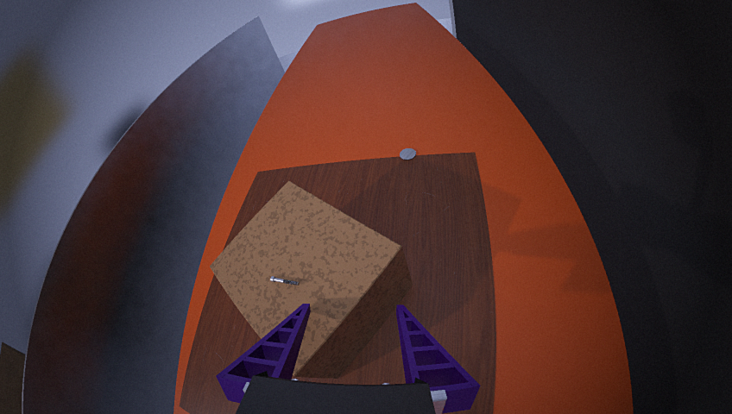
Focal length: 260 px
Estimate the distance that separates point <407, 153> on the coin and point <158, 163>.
63.2 cm.
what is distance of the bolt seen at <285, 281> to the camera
18.7 cm.
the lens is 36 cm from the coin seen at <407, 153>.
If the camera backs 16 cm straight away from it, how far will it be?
52 cm.
